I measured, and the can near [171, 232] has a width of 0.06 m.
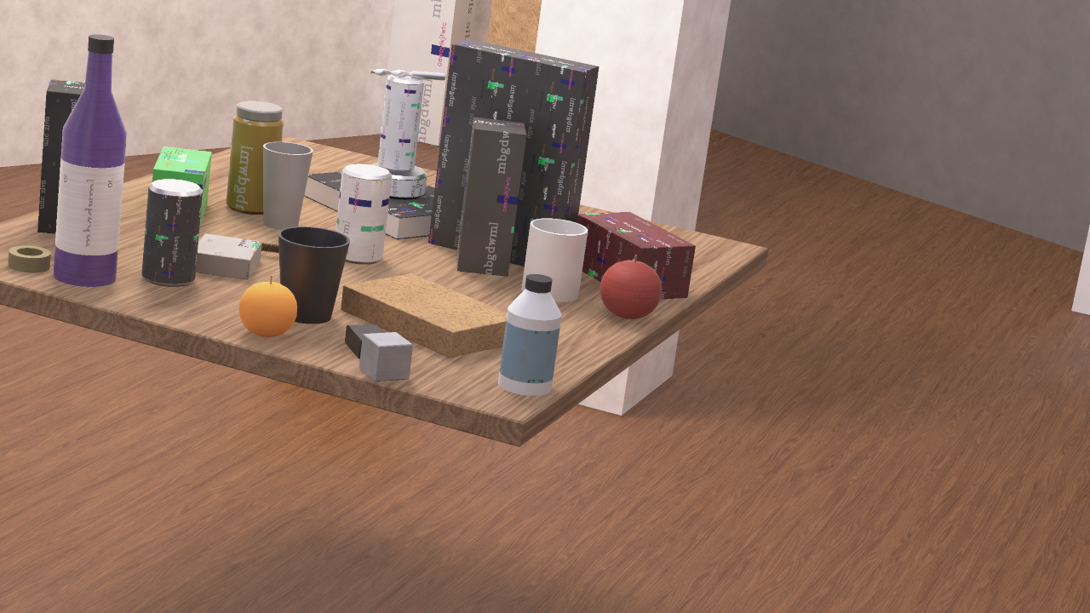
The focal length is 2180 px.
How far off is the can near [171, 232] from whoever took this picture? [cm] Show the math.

Actual span = 6.0 cm (your figure)
Edges: (144, 230), (199, 235)
Span in the image = √((199 − 144)² + (235 − 230)²) = 55 px
Distance = focal length × actual span ÷ span in the image = 2180 × 6.0 ÷ 55 = 237.8 cm
